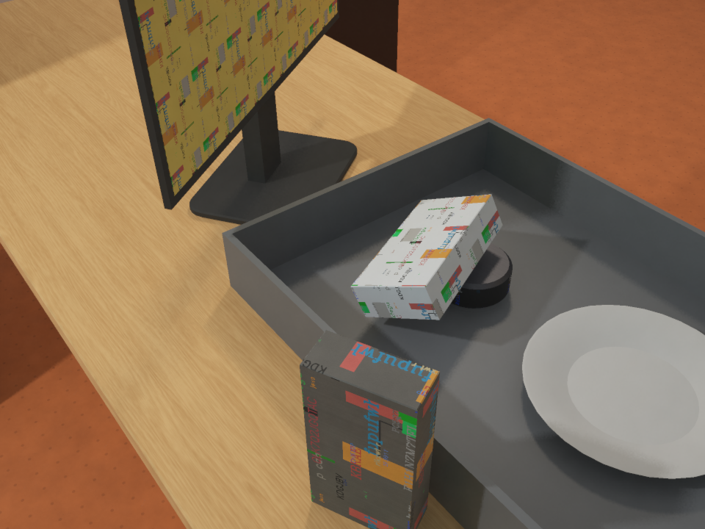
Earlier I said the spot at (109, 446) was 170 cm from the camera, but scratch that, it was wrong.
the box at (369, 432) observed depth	51.2 cm.
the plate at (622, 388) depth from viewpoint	69.4 cm.
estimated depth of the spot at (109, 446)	139.1 cm.
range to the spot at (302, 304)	68.9 cm.
